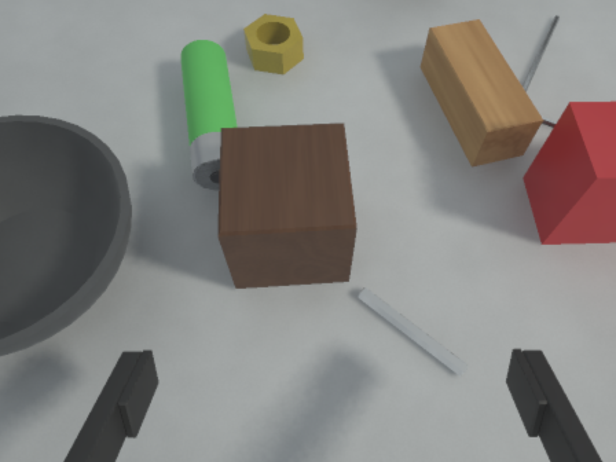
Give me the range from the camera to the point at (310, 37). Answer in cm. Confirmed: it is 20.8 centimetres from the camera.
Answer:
20.8 centimetres.
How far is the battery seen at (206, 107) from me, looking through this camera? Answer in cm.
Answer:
16.8 centimetres.
